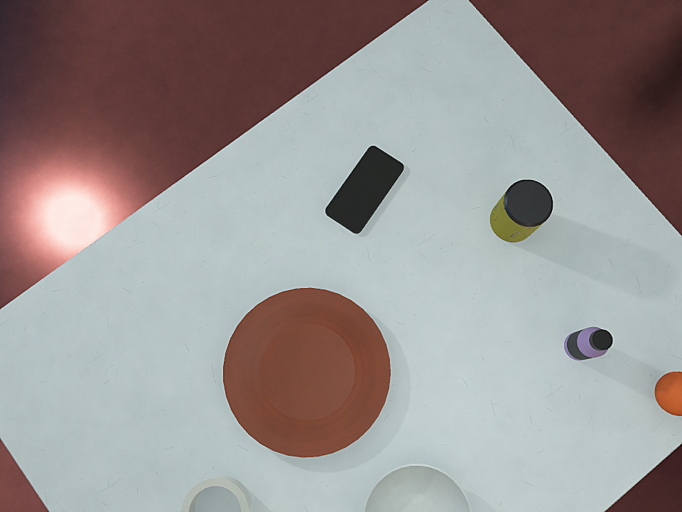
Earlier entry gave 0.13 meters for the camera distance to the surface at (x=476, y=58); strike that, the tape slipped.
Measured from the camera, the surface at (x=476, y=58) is 1.25 meters away.
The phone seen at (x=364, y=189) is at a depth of 1.191 meters.
